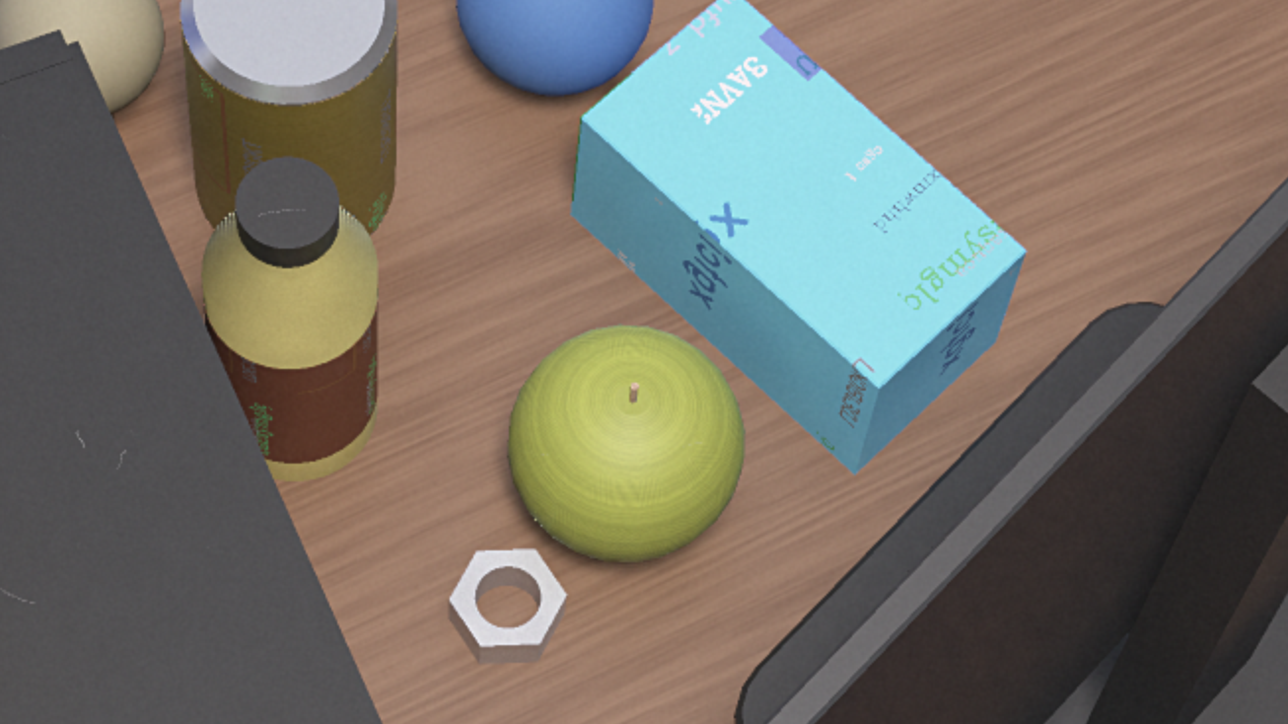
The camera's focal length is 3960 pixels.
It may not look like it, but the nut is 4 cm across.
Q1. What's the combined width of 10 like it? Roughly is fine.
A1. 40 cm

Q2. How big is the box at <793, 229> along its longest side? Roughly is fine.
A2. approx. 16 cm

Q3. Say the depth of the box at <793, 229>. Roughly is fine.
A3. approx. 140 cm

